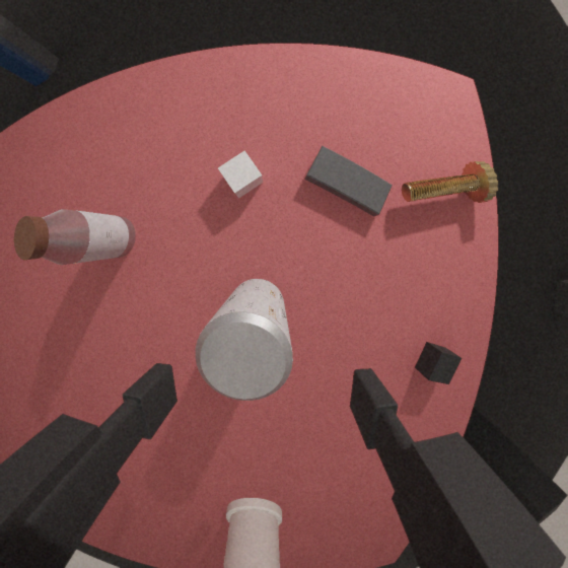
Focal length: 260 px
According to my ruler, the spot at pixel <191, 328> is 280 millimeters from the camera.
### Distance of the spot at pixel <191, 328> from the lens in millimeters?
280 millimeters

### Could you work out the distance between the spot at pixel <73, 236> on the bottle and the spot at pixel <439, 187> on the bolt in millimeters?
~344 millimeters

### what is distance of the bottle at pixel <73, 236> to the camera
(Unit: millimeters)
~159 millimeters

